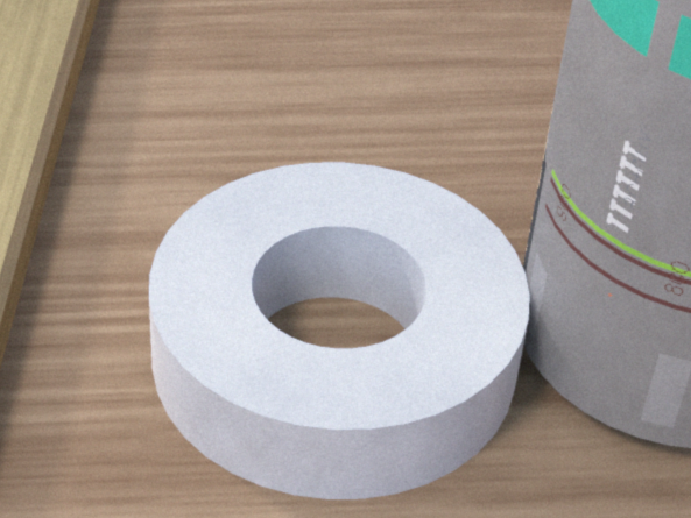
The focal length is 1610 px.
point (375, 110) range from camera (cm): 36
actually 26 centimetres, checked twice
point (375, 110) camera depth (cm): 26
